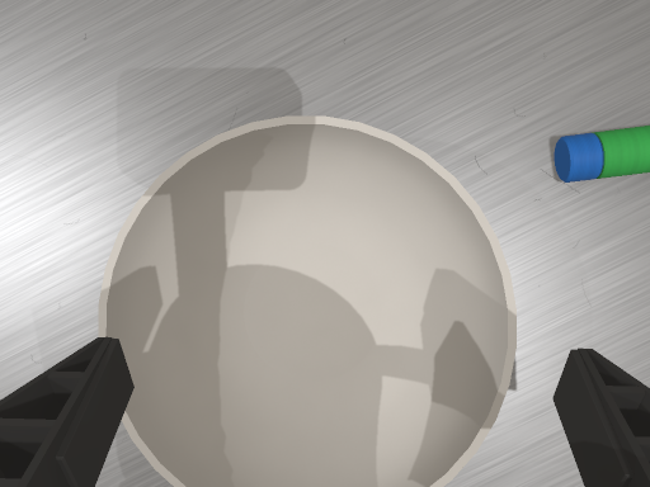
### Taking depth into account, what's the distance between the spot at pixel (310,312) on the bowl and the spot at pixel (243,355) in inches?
1.4 inches

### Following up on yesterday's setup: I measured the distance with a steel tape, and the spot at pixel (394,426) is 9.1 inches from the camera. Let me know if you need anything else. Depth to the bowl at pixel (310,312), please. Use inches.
9.7 inches

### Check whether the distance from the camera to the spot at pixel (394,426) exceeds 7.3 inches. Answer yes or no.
yes

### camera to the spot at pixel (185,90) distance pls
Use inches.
10 inches

